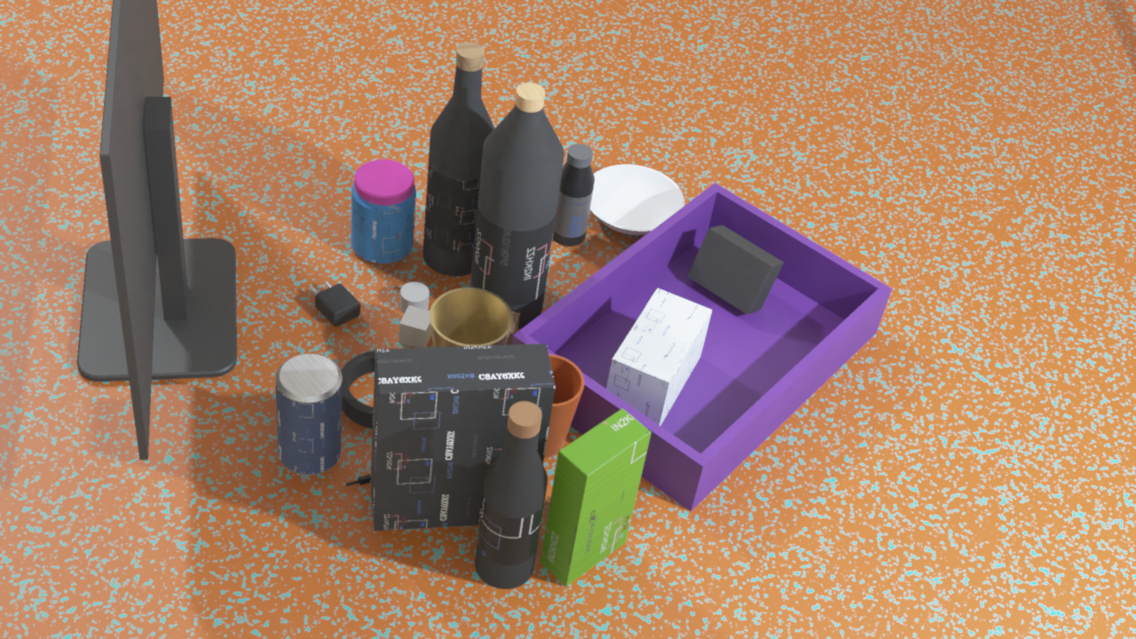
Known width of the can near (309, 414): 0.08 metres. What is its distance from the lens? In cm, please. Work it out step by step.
True span = 8.0 cm (as stated)
Endpoints: (277, 414), (341, 414)
Span in pixels = 341 - 277 = 64 px
Focal length ≈ 1530 px
Distance = focal length * true span / span in pixels = 1530 * 8.0 / 64 = 191.2 cm
